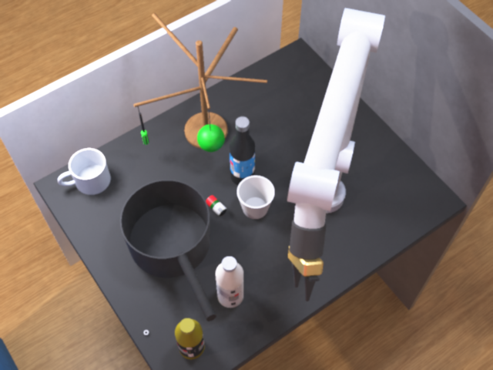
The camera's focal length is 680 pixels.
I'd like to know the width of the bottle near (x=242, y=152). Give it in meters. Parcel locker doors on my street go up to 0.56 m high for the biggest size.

Approx. 0.06 m.

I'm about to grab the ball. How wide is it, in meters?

Approx. 0.06 m.

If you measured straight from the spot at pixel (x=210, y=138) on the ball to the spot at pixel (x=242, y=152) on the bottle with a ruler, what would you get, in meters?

Approx. 0.09 m.

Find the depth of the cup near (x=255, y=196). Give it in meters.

Approx. 1.68 m.

